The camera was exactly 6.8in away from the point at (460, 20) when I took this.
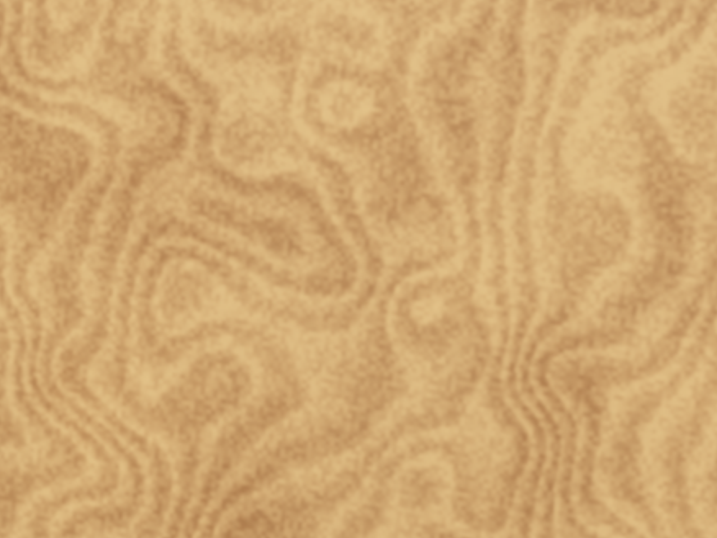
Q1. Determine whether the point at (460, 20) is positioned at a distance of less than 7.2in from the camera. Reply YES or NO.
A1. YES

